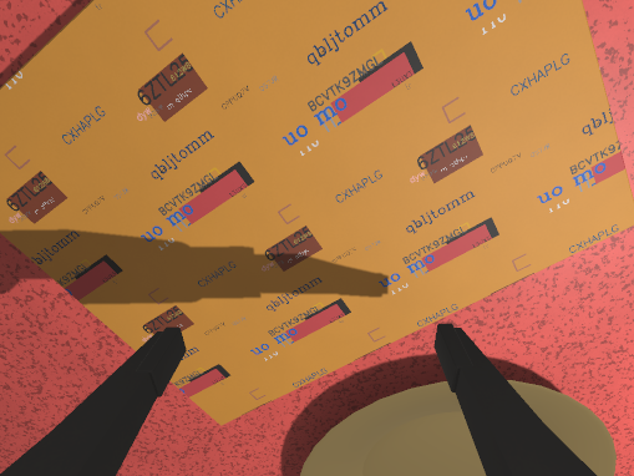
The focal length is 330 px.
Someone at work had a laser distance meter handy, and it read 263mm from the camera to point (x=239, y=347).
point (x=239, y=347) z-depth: 263mm.
